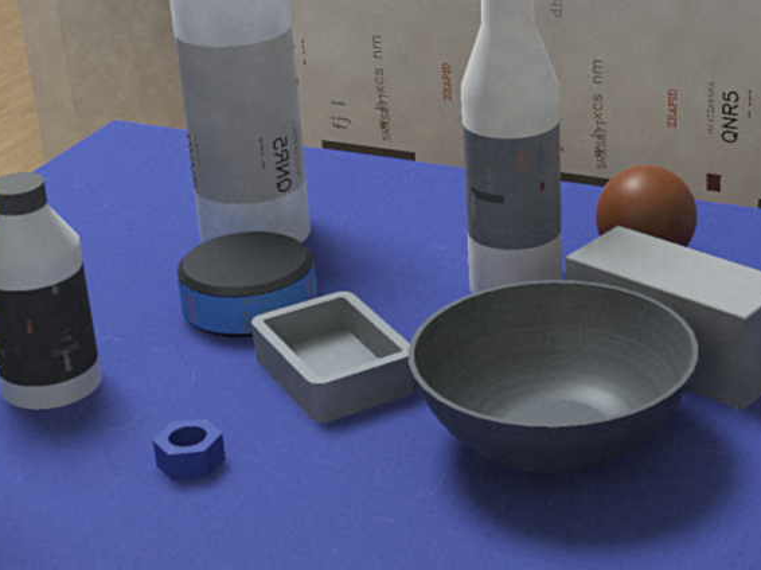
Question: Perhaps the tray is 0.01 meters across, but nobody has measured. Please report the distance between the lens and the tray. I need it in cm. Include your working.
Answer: Actual span ≈ 7.8 cm
Endpoints: (271, 375), (397, 333)
Span in pixels = √((397 − 271)² + (375 − 333)²) = 133 px
Focal length ≈ 1640 px
Depth = focal length × actual span ÷ span in pixels = 1640 × 7.8 ÷ 133 = 96.2 cm
